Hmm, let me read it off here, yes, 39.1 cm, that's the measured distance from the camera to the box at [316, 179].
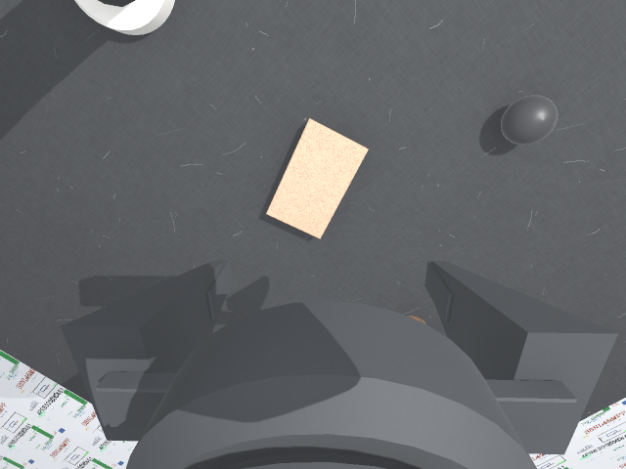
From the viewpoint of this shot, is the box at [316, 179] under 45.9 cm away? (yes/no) yes
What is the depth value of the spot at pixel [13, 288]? 50.1 cm
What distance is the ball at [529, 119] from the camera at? 34.1 cm
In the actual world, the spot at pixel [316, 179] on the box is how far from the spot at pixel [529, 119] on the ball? 24.9 cm
